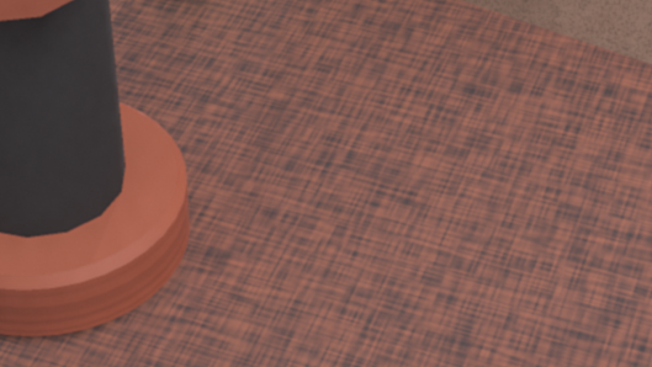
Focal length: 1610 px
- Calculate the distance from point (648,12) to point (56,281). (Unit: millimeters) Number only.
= 317
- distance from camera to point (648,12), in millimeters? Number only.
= 766
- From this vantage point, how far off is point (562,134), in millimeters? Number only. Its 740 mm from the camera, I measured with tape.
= 740
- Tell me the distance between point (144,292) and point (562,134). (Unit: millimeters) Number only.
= 213
